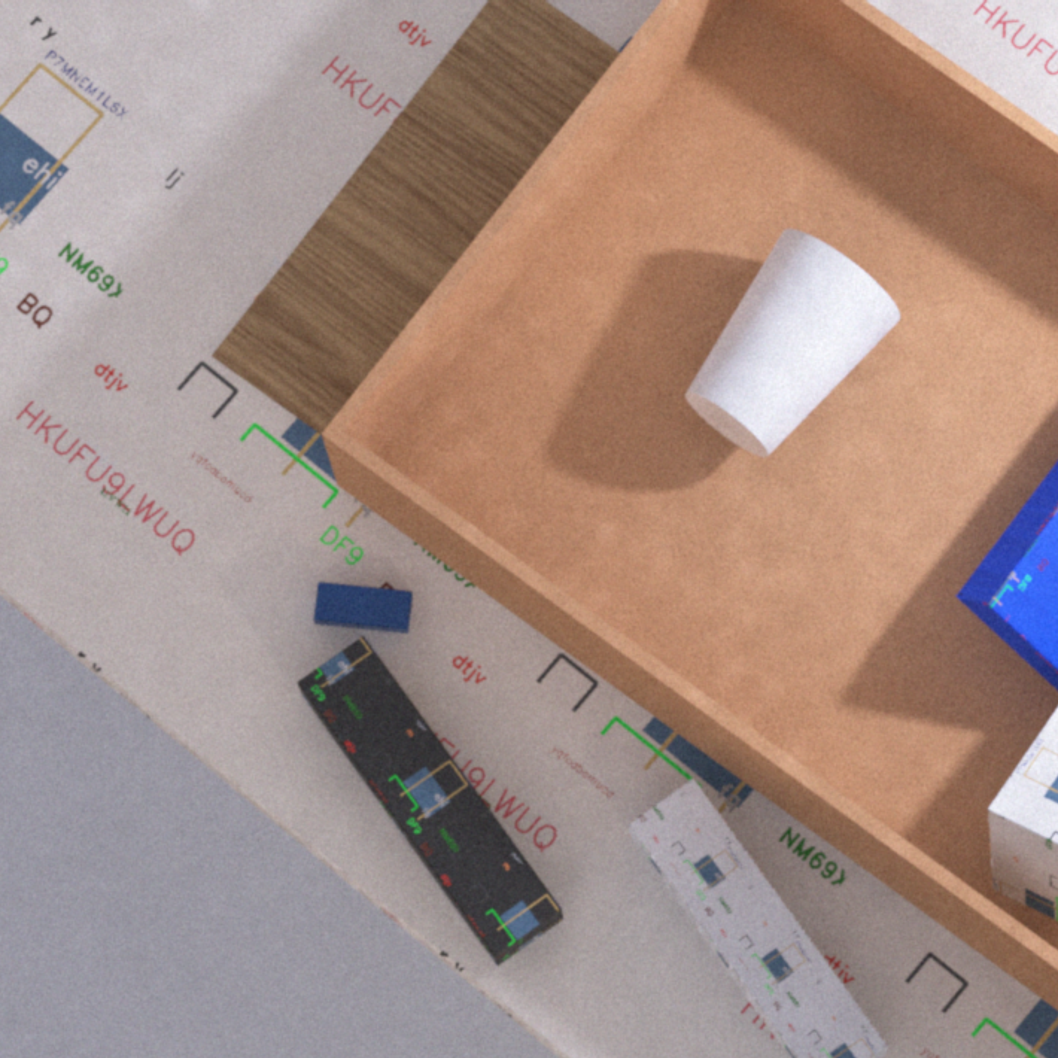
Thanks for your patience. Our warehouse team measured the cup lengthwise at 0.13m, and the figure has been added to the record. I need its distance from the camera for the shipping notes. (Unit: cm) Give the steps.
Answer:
Real size: about 13.0 cm (from the question)
Edge pixels: (723, 433), (851, 261)
Size in pixels = sqrt((851 - 723)^2 + (433 - 261)^2) = 214 px
Focal length: about 5160 px
Depth = focal length * real size / size in pixels = 5160 * 13.0 / 214 = 313.5 cm
